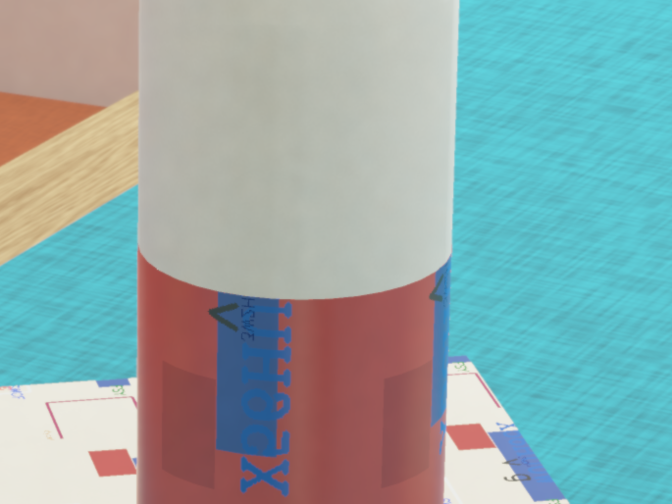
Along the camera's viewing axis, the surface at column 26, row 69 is 392 centimetres out.
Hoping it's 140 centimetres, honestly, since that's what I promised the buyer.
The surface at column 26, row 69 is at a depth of 392 centimetres.
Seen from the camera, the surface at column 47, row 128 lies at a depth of 384 centimetres.
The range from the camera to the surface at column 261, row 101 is 114 centimetres.
